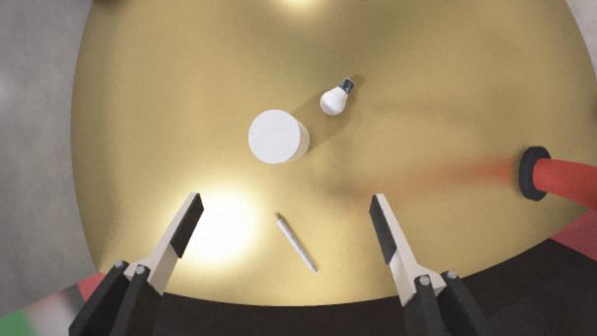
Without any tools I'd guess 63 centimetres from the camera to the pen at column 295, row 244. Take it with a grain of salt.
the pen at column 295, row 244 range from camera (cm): 29
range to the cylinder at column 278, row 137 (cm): 22
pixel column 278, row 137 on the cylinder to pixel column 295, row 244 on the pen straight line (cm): 15
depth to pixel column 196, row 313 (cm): 57
